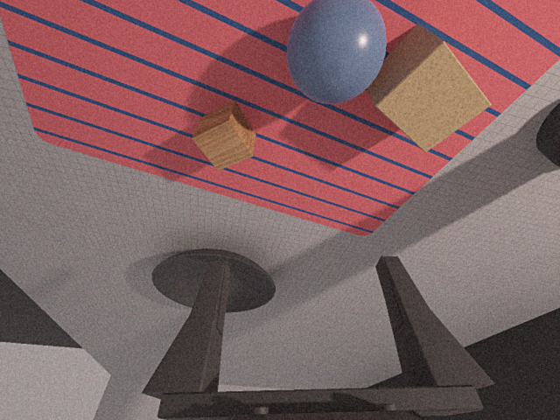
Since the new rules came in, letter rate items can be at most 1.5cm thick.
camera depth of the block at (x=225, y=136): 21cm
